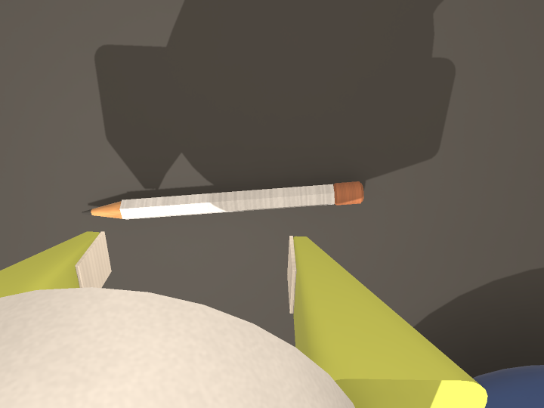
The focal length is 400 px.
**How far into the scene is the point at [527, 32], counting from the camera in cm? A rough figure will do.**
14

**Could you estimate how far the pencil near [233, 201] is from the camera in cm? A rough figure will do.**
16

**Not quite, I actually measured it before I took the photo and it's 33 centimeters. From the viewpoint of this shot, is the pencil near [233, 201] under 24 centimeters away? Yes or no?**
No.

